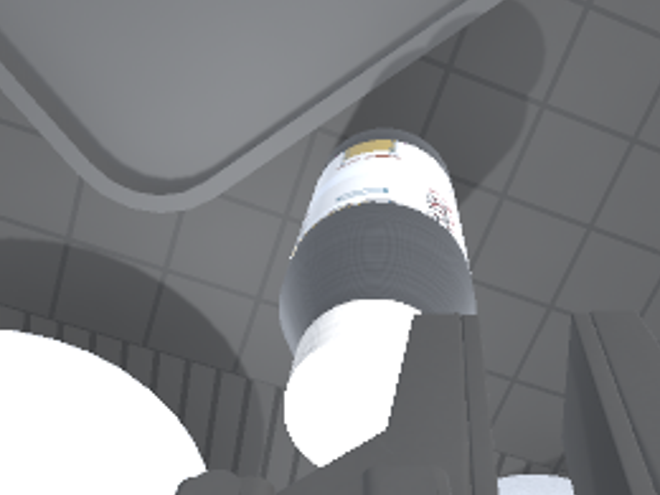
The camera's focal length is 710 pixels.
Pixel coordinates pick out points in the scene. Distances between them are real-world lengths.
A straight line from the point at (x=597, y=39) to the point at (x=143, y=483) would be 0.225 m long.
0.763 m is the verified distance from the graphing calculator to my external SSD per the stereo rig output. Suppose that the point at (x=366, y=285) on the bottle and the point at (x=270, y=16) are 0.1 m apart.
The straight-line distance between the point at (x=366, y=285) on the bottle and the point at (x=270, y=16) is 0.1 m.
